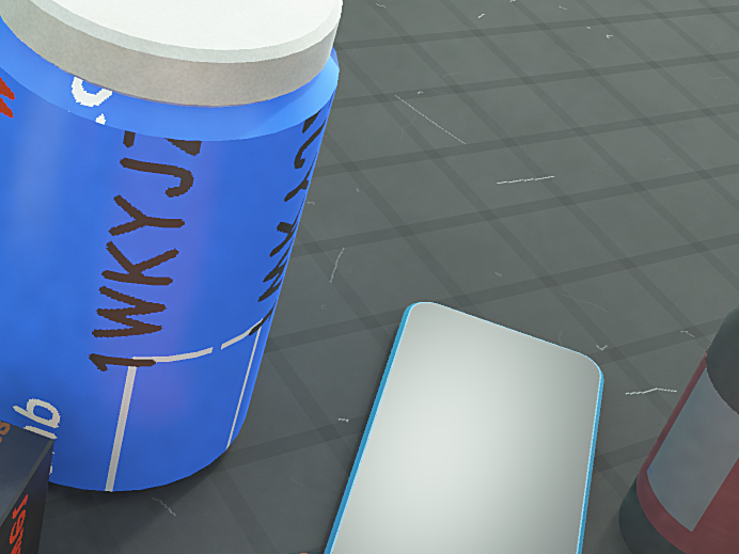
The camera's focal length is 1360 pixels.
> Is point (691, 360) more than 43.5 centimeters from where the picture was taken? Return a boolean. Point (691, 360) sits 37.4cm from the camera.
false
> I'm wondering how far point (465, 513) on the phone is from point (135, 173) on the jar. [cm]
I get 11.6 centimeters.
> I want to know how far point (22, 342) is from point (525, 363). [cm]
I get 13.6 centimeters.
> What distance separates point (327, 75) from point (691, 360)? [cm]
I get 16.8 centimeters.
